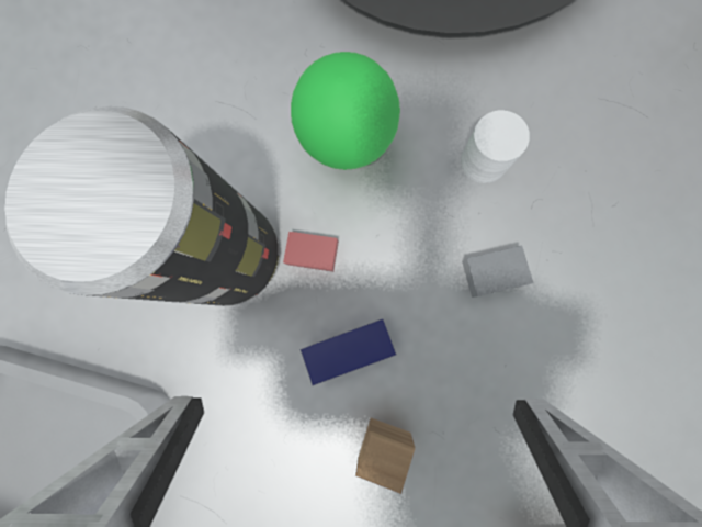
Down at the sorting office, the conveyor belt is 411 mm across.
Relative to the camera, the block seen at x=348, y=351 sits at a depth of 213 mm.
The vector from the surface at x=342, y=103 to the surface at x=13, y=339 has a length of 257 mm.
